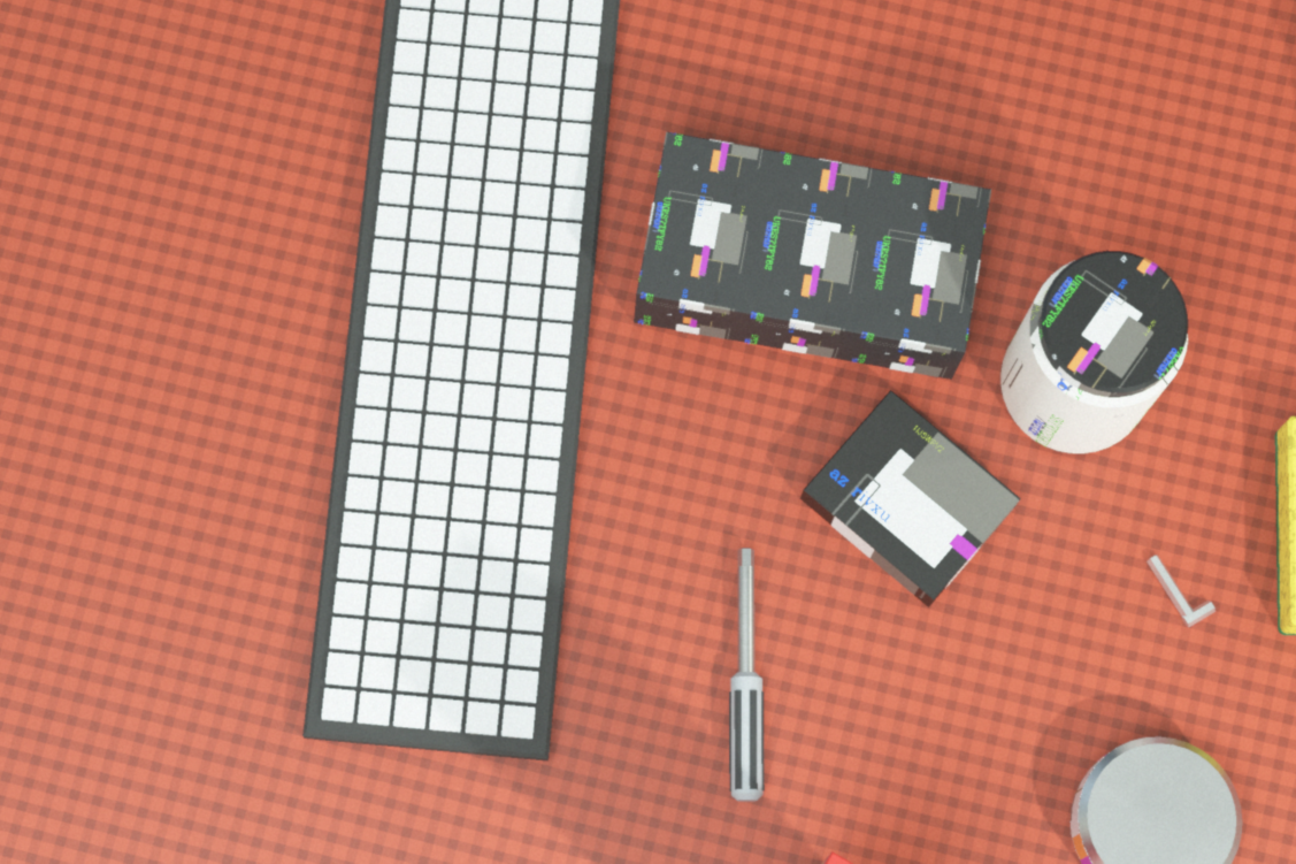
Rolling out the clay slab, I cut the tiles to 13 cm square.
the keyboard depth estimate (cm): 172
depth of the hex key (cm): 170
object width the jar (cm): 8
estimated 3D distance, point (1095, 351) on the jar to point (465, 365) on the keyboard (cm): 34
